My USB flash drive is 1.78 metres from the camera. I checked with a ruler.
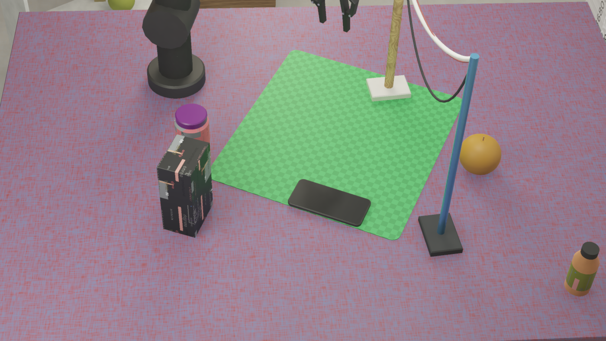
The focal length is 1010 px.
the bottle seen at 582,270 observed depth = 1.77 metres
